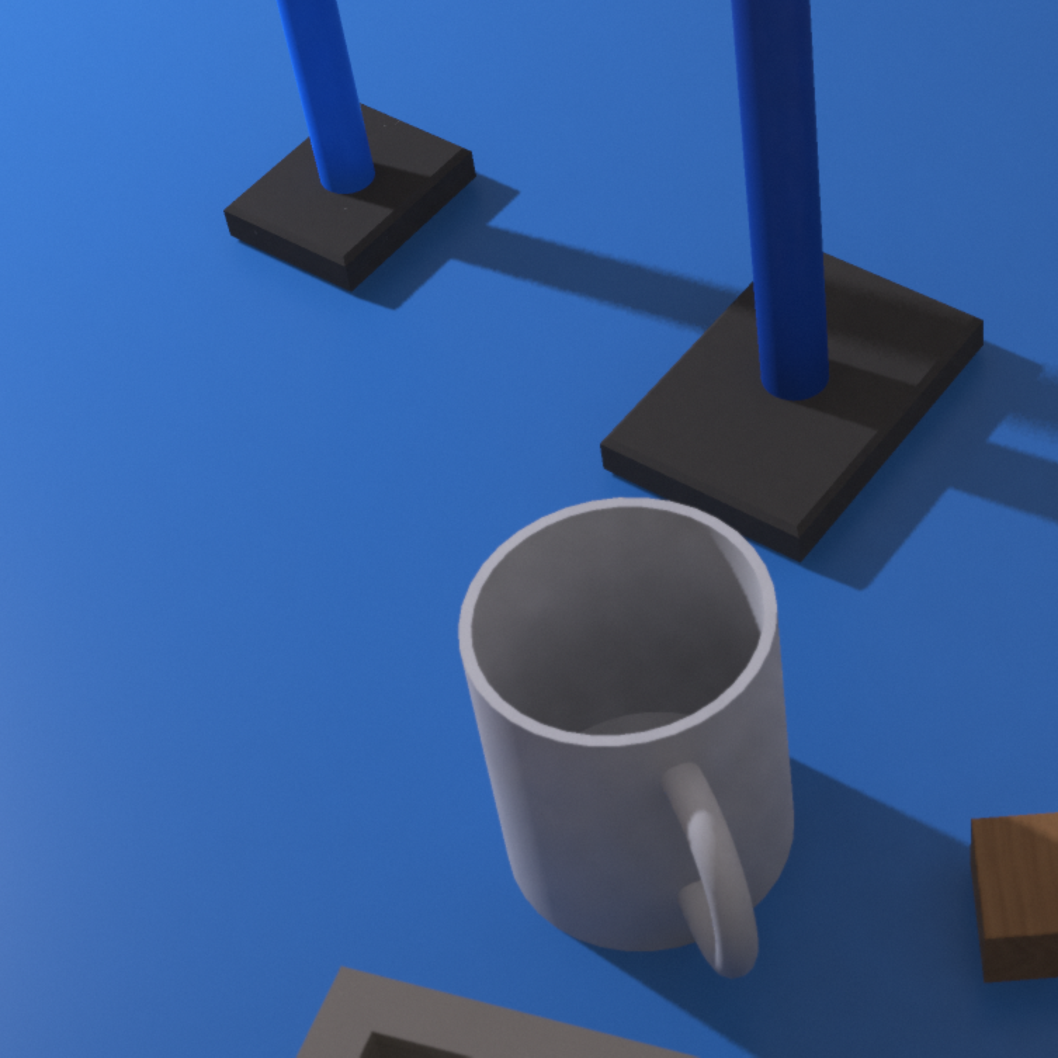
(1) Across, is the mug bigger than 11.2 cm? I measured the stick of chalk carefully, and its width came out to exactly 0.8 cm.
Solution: no
